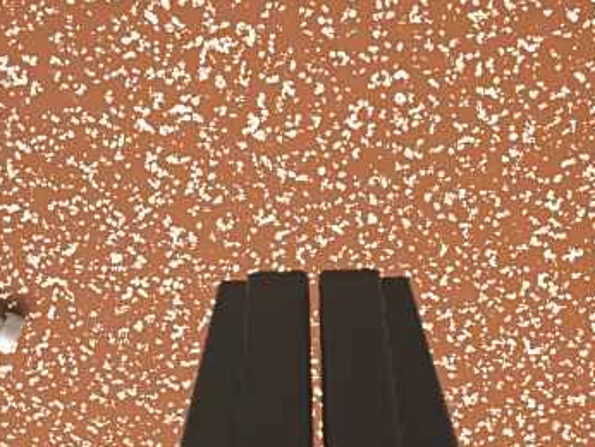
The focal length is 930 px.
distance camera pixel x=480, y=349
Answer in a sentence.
The camera is separated from pixel x=480, y=349 by 23.6 cm.

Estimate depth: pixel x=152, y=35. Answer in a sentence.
The distance between the lens and pixel x=152, y=35 is 19.5 cm.

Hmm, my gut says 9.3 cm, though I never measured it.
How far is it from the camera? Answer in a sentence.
The camera sees pixel x=152, y=35 at a depth of 19.5 cm.

